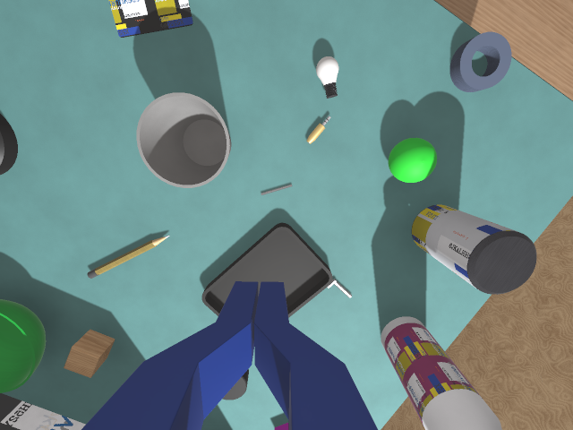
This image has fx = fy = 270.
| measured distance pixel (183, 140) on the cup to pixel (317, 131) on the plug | 16.5 cm |
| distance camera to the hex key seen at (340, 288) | 38.5 cm |
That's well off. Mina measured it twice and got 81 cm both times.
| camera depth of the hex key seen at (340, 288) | 81 cm |
